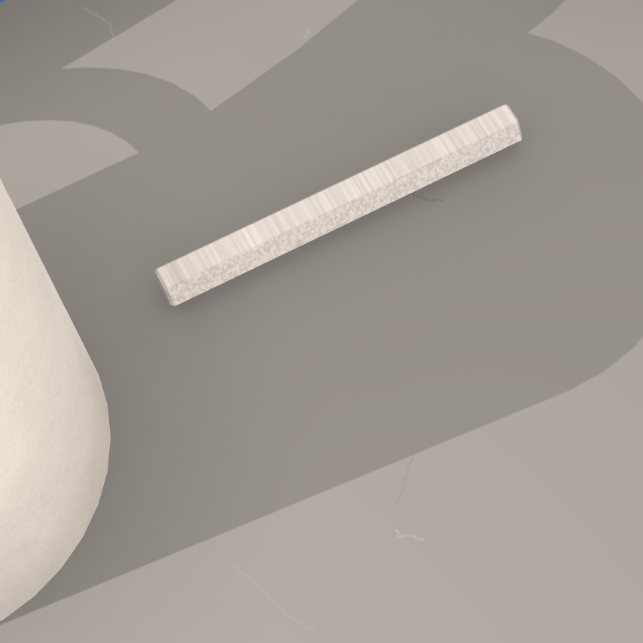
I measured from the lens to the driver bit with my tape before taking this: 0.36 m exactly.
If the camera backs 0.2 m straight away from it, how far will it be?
It works out to 0.56 m.
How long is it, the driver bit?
The true length of the driver bit, not its pixel size, is 0.098 m.
